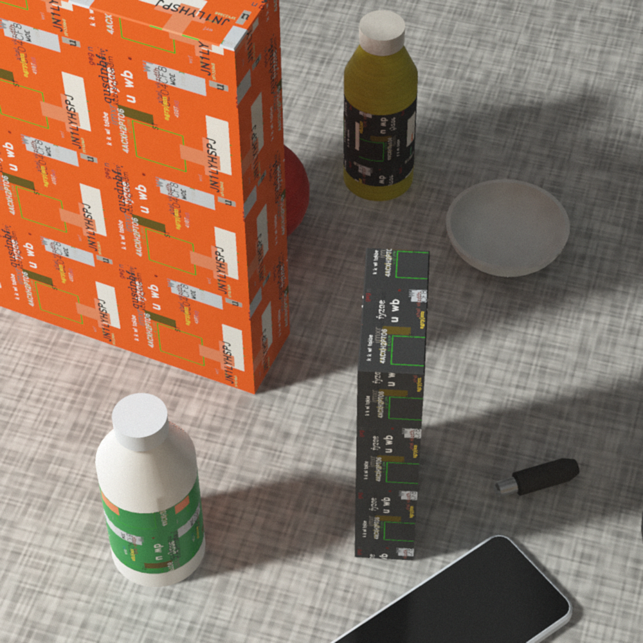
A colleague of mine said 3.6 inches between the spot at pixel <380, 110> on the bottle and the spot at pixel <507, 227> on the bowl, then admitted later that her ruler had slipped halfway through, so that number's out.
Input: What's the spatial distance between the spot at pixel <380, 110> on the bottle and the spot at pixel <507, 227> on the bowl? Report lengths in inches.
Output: ~4.9 inches
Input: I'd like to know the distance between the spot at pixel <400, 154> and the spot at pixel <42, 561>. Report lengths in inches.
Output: It comes to 14.7 inches.
